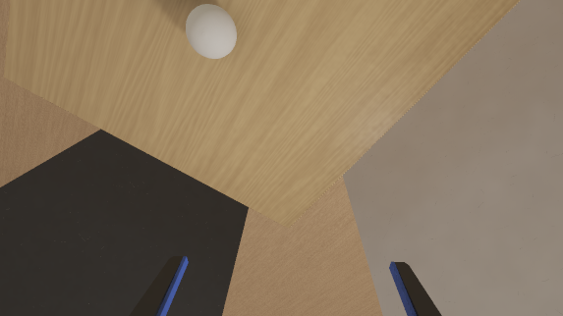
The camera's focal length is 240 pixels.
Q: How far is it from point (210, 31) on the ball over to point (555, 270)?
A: 512 millimeters.
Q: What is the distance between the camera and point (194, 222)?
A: 698 millimeters.
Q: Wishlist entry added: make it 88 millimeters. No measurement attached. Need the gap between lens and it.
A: 698 millimeters.
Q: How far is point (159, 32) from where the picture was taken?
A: 311 millimeters.
